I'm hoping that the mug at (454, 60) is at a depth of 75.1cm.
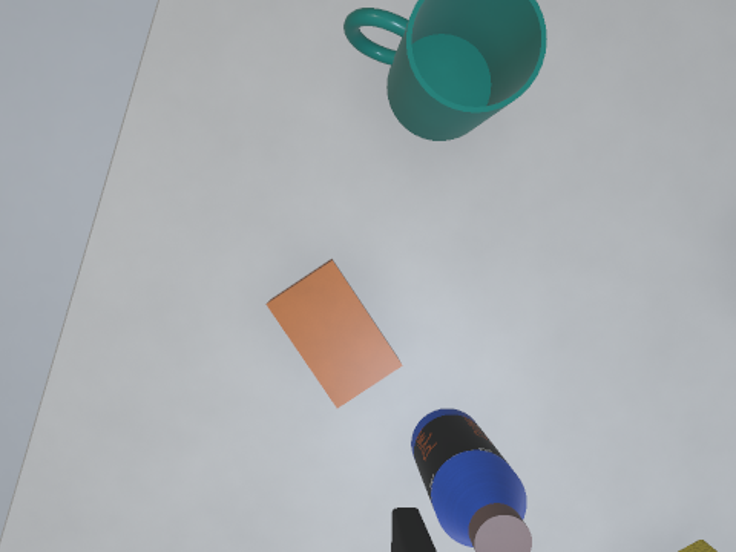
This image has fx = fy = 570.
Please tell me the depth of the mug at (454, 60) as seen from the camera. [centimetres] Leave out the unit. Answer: 41.3
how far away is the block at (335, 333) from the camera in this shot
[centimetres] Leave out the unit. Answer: 39.7
